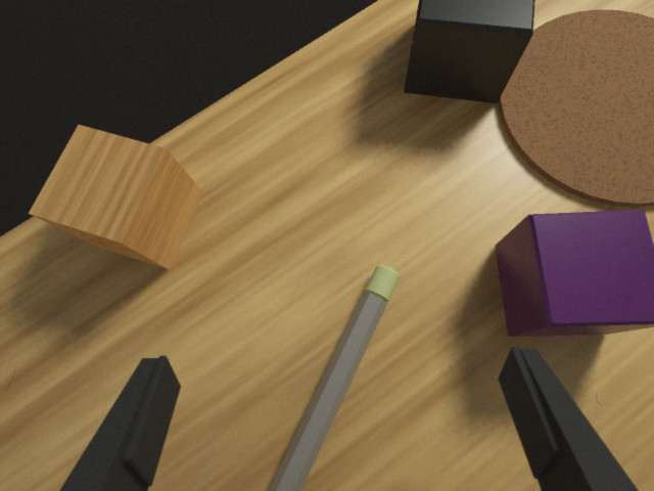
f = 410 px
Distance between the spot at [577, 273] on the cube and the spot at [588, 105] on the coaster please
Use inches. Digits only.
3.9

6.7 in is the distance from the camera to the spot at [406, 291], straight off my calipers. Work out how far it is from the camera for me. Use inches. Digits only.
6.7

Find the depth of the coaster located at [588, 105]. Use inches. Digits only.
7.3

